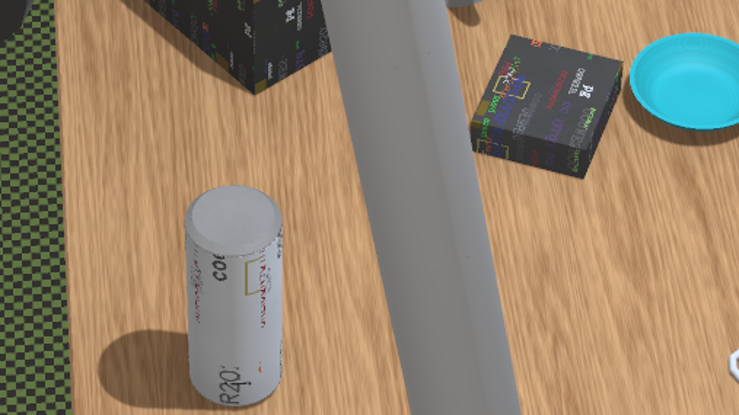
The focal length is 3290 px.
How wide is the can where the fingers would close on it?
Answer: roughly 0.05 m
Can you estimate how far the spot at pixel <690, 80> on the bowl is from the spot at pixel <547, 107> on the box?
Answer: roughly 0.11 m
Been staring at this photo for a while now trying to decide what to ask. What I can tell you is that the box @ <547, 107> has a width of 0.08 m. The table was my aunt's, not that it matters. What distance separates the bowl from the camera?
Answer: roughly 2.15 m
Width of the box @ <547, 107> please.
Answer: 0.08 m
